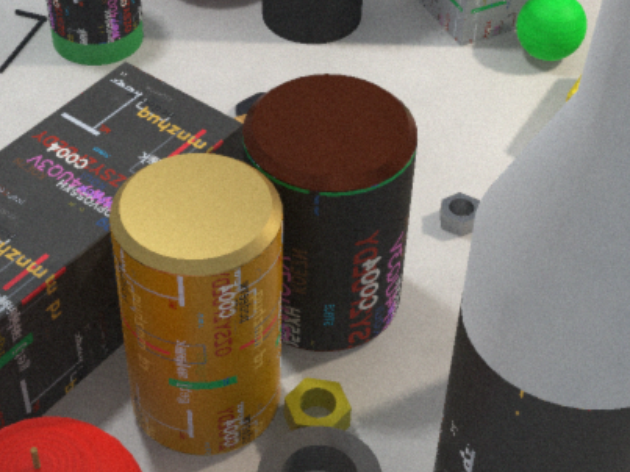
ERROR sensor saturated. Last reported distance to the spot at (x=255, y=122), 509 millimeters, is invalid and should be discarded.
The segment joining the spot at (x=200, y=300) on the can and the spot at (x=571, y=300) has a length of 162 millimeters.
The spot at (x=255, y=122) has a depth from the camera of 546 millimeters.
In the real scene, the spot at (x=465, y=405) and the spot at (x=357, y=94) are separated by 176 millimeters, point to point.
